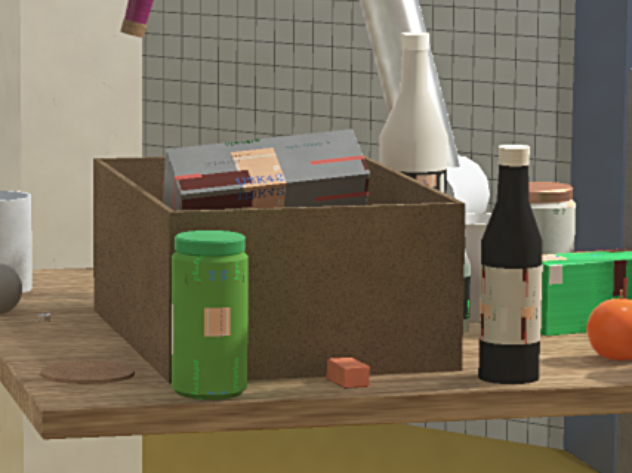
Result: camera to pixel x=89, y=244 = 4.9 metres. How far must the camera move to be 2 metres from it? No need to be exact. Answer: 2.9 metres
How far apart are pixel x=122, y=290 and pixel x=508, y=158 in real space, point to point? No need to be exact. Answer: 0.5 metres
